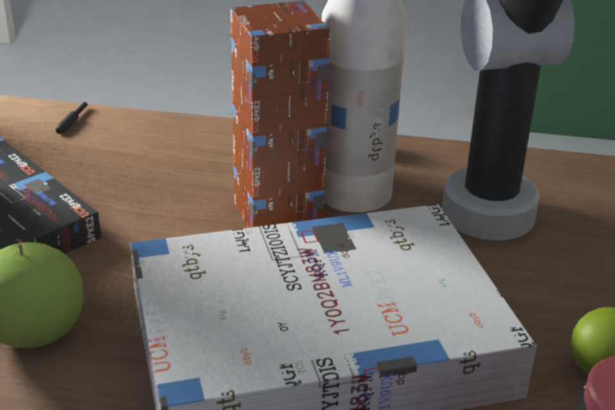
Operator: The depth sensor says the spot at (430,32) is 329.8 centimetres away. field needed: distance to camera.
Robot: 329.8 centimetres
